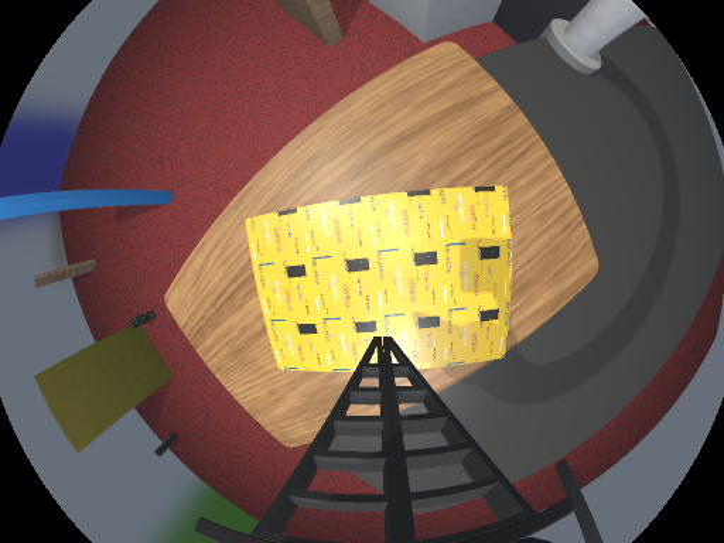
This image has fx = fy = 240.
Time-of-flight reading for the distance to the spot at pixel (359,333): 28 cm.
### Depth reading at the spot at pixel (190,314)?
38 cm

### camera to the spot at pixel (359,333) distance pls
28 cm

